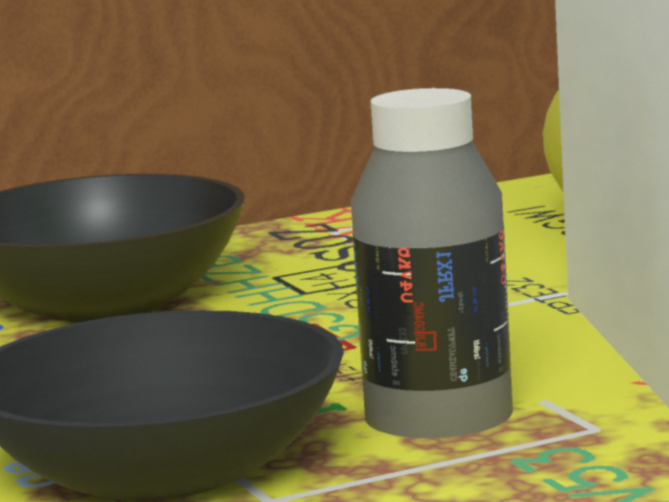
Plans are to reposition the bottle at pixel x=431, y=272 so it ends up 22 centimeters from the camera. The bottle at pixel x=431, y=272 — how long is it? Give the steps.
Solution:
Depth: about 72.1 cm
Edges: (420, 89), (439, 437)
Size in the image = sqrt((439 - 420)^2 + (437 - 89)^2) = 349 px
Focal length: about 2400 px
Real size = depth * size in the image / focal length = 72.1 * 349 / 2400 = 10.5 cm
